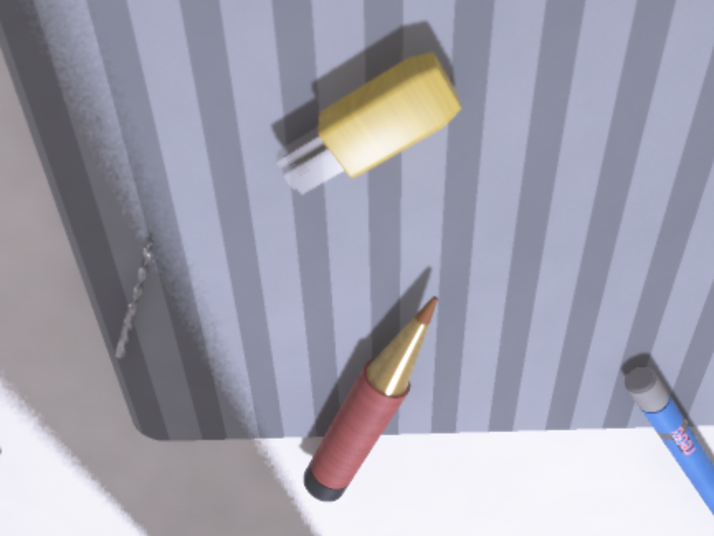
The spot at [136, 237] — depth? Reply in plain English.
The range from the camera to the spot at [136, 237] is 0.203 meters.
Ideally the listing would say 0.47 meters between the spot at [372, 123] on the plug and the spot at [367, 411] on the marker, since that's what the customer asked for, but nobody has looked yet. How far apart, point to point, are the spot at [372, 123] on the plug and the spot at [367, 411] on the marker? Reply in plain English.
Straight-line distance, the spot at [372, 123] on the plug to the spot at [367, 411] on the marker: 0.103 meters.
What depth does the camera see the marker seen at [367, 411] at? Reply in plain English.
The camera is separated from the marker seen at [367, 411] by 0.226 meters.
